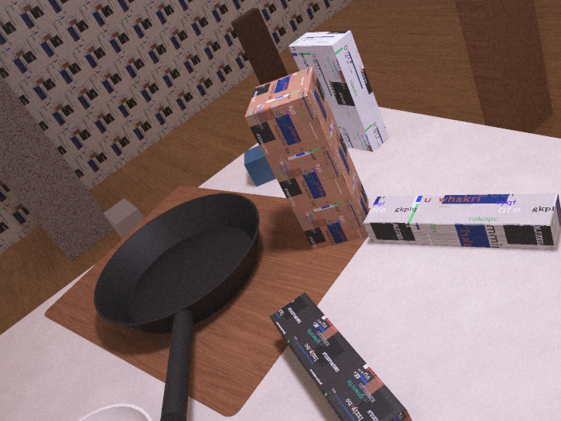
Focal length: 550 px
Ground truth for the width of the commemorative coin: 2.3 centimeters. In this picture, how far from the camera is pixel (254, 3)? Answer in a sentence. It's about 386.4 centimeters away.
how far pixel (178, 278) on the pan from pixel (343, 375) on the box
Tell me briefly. 34 centimeters or so.
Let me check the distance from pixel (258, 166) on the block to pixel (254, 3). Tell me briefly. About 332.5 centimeters apart.
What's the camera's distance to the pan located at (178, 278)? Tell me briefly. 74.5 centimeters from the camera.
